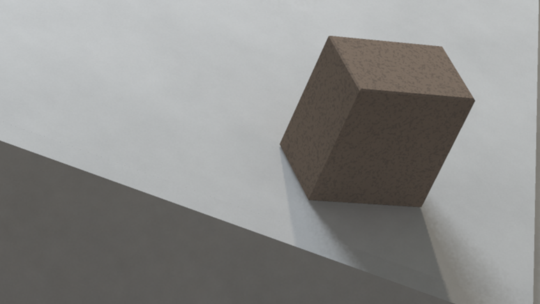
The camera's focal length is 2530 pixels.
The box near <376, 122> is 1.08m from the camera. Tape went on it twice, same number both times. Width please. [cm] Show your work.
Depth ~ 108.0 cm, as given
Endpoints: (304, 91), (447, 155)
Apparent size = sqrt((447 - 304)**2 + (155 - 91)**2) = 157 px
Actual size = depth * apparent size / focal length = 108.0 * 157 / 2530 = 6.7 cm
